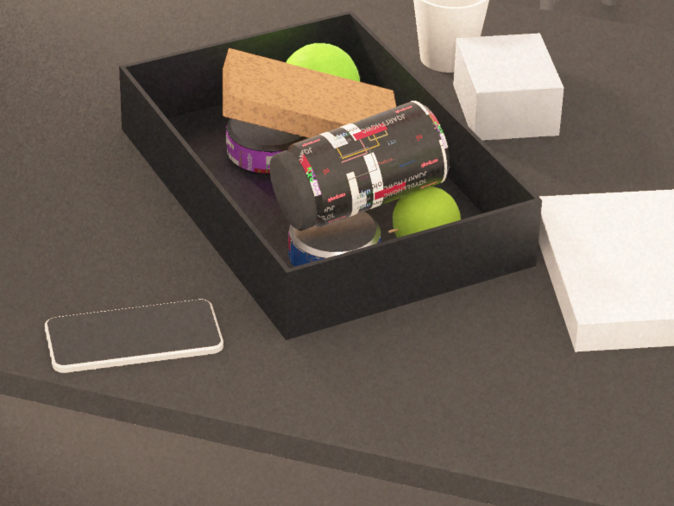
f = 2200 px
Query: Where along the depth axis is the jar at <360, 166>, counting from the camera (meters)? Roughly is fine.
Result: About 2 metres
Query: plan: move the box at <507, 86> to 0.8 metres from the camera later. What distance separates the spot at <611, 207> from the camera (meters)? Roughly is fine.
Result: About 2.1 metres
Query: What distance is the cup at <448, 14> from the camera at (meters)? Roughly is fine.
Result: About 2.3 metres
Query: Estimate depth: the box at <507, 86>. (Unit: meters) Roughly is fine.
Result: About 2.2 metres
